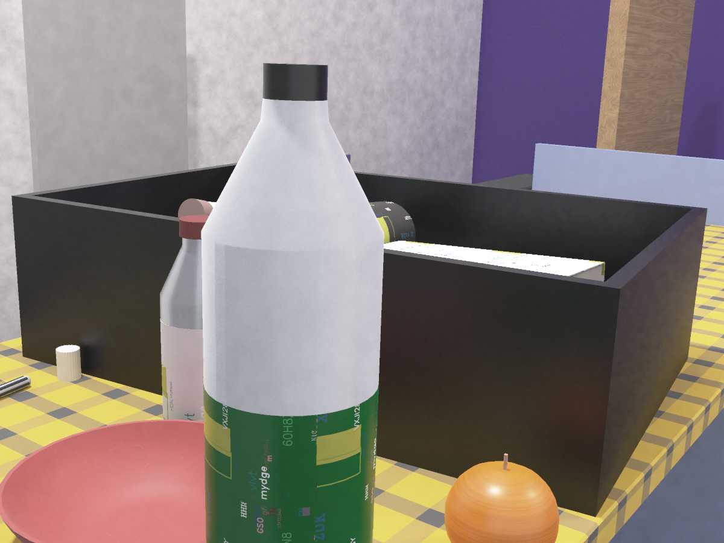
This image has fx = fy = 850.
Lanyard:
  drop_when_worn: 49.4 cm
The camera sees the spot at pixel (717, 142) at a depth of 388.2 cm.
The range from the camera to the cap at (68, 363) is 82.7 cm.
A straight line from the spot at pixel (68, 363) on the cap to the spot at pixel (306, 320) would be 52.1 cm long.
